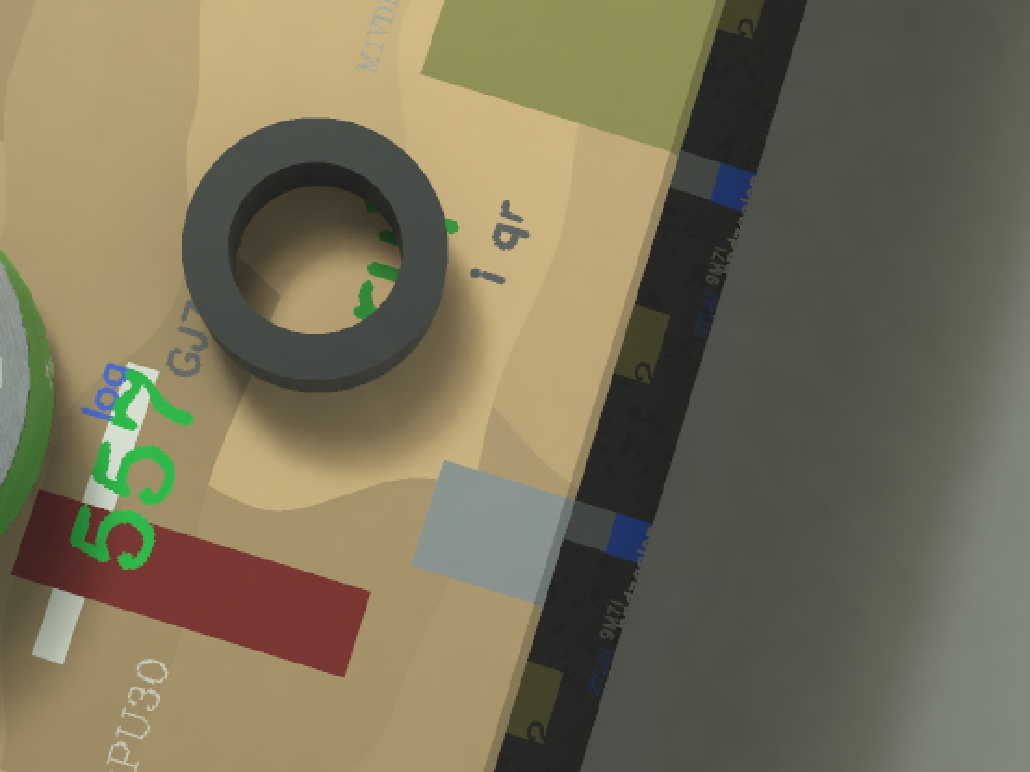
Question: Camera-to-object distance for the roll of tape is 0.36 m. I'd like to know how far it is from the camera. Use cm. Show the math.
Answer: Depth = 36.0 cm (from the question)
There's nothing to calculate: the depth is 36.0 cm.
